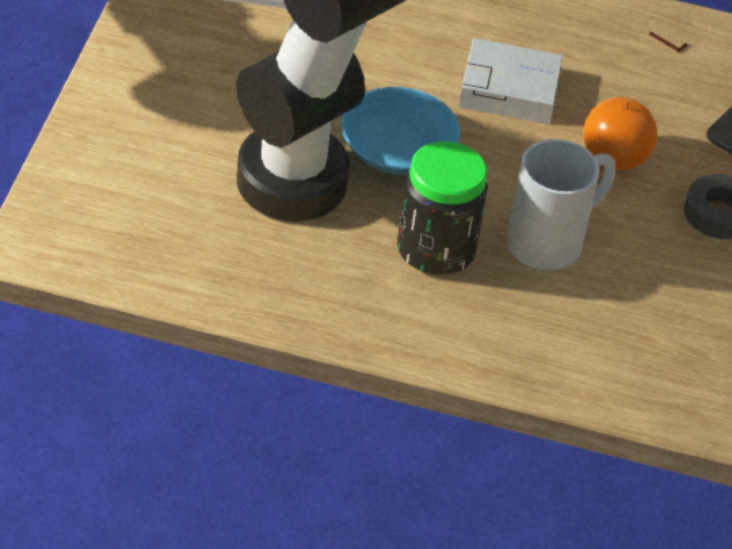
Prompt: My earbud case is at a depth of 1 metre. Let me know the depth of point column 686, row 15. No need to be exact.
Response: Around 2.4 metres.

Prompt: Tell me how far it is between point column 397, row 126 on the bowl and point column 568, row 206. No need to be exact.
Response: About 0.2 metres, straight-line.

